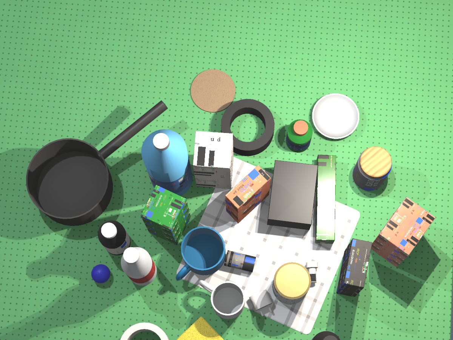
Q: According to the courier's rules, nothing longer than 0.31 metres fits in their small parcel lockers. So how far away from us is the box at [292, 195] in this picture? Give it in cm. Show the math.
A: True size ≈ 8.9 cm
Edge pixels: (271, 192), (314, 197)
Size in pixels = sqrt((314 - 271)^2 + (197 - 192)^2) = 43 px
Focal length ≈ 1030 px
Distance from the camera = focal length * true size / size in pixels = 1030 * 8.9 / 43 = 213.2 cm
